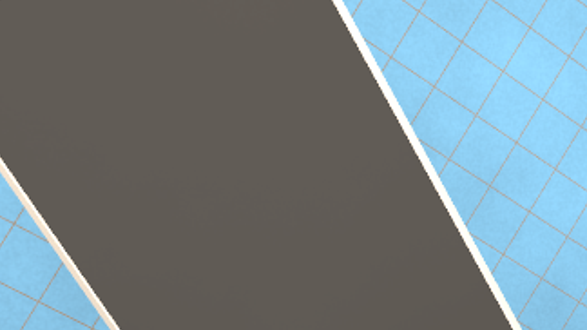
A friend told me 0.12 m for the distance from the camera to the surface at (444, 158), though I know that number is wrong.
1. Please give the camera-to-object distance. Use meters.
The surface at (444, 158) sits about 0.139 m away.
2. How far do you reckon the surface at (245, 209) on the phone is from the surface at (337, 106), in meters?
Straight line: 0.027 m.
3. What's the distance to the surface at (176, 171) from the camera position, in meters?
Around 0.127 m.
